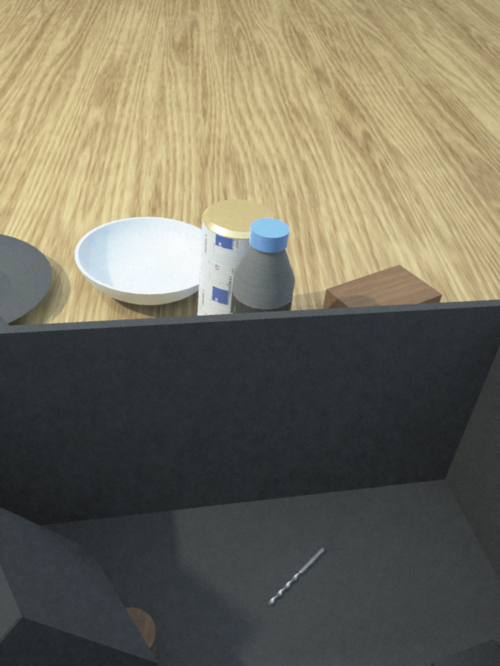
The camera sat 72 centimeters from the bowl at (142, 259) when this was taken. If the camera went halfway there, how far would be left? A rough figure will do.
36 centimeters
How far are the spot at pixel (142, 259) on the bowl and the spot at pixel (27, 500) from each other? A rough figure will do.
Approx. 34 centimeters
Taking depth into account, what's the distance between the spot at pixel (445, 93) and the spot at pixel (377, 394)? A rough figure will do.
Approx. 102 centimeters
